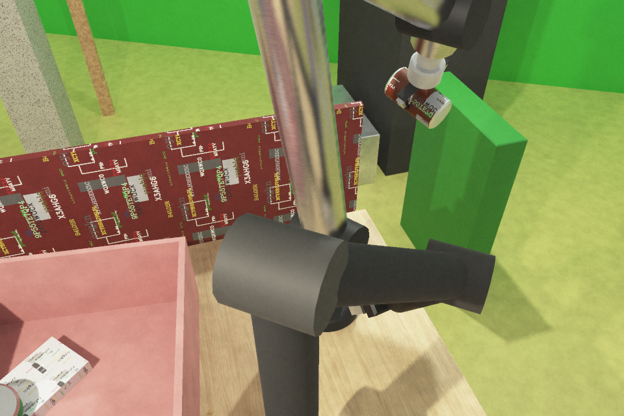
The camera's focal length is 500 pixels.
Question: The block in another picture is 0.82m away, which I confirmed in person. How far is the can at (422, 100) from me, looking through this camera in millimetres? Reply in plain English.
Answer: Roughly 955 millimeters from the viewpoint.

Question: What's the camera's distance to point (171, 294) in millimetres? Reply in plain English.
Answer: Approximately 1014 millimeters.

